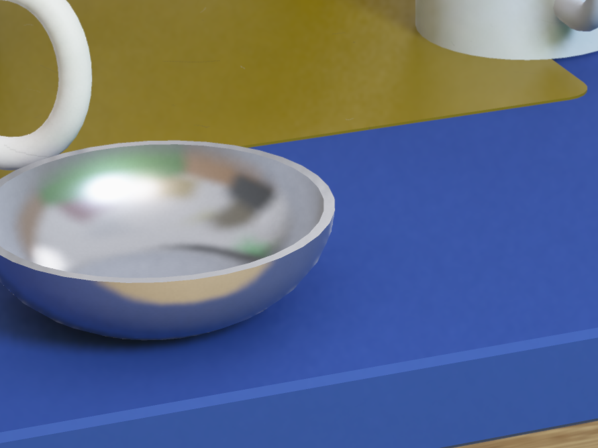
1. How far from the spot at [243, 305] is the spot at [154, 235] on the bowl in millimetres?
77 millimeters
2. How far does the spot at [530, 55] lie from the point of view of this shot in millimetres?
895 millimeters
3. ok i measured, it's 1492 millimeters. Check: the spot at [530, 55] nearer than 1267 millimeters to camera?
Nope
